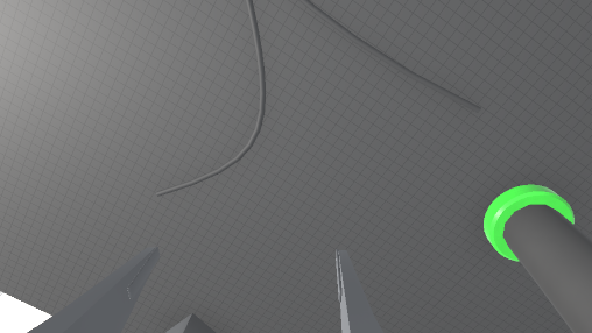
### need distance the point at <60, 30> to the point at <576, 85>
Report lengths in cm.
52cm

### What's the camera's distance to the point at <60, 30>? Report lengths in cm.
36.8cm

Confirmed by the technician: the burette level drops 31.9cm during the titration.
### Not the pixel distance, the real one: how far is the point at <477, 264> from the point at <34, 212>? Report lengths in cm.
54.3cm

